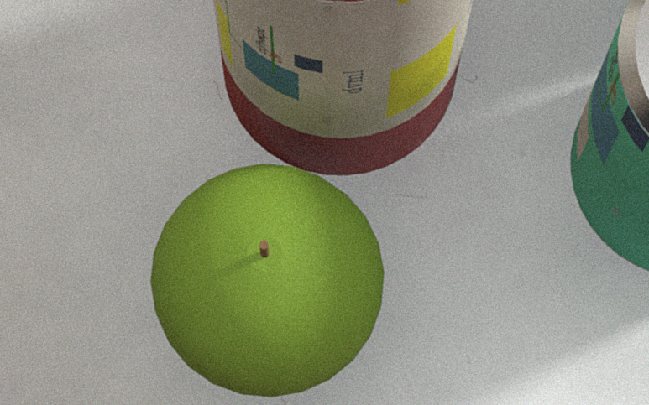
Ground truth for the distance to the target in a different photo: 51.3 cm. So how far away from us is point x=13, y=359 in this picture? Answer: 61.4 cm.
